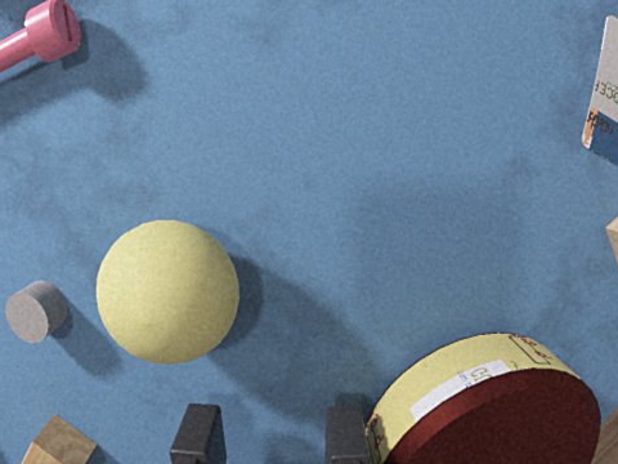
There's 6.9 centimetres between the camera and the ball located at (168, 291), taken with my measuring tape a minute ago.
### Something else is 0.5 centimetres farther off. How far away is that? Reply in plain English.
That would be 7.4 centimetres.

